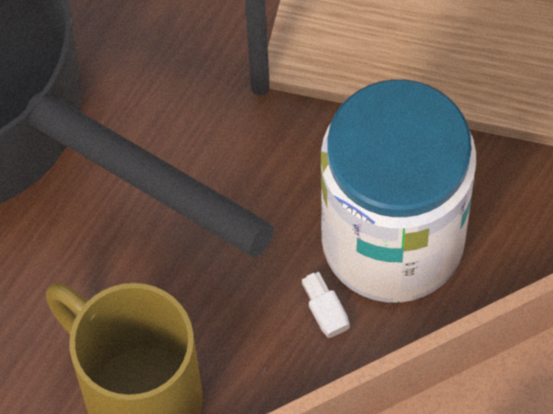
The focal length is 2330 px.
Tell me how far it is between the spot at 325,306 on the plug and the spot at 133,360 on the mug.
0.12 m
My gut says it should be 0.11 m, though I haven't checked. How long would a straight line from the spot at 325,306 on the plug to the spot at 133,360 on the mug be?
0.12 m
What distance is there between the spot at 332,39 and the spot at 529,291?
0.24 m
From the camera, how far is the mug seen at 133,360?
1.42 m
